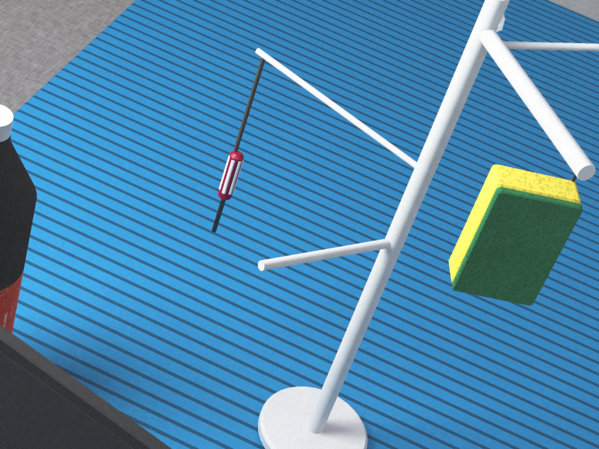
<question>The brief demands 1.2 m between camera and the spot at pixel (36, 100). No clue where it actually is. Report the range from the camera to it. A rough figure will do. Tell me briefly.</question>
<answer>1.55 m or so.</answer>
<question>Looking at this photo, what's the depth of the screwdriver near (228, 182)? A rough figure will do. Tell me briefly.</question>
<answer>It's roughly 1.18 m from the lens.</answer>
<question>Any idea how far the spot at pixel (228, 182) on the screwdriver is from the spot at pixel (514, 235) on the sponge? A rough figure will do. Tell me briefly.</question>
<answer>I'd say 0.39 m.</answer>
